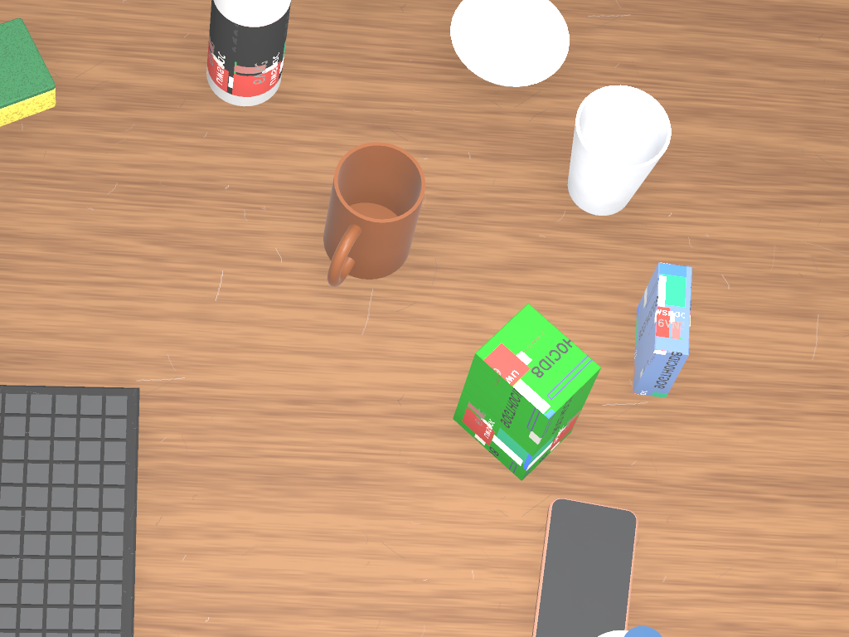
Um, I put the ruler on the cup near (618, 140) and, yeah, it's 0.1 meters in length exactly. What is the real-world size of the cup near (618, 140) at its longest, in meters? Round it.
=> 0.1 meters end to end.
